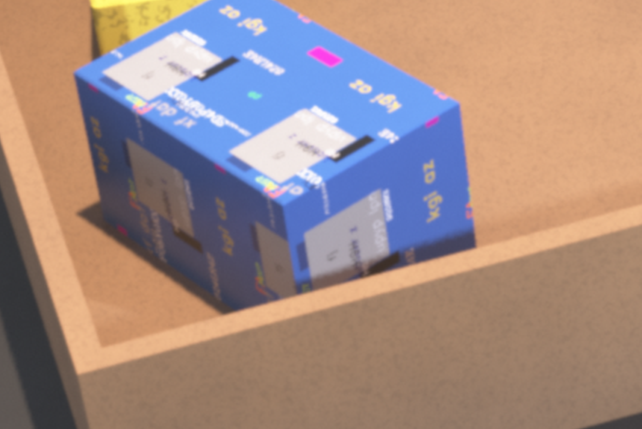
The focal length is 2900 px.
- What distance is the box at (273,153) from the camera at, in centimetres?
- 97.4 centimeters.
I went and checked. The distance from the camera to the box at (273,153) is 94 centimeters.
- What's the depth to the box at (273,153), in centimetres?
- 94 centimeters.
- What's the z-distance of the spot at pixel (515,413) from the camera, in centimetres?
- 90.6 centimeters.
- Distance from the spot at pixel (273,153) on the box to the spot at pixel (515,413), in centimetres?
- 11.6 centimeters.
